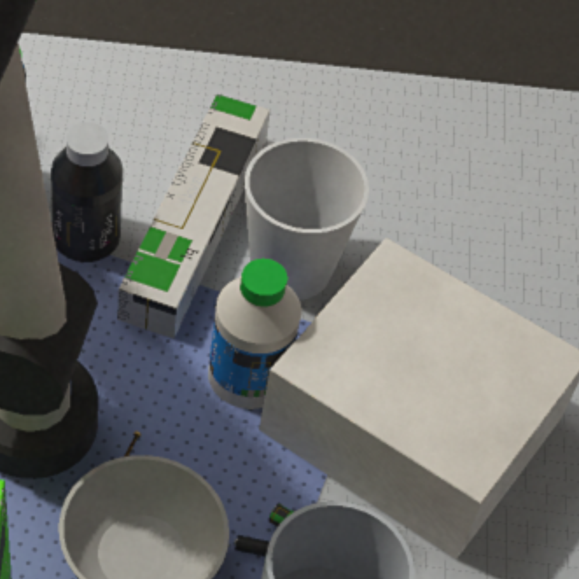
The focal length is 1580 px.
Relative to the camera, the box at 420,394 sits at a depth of 1.028 metres.
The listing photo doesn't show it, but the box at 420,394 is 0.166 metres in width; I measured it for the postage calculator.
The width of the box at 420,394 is 0.166 metres.
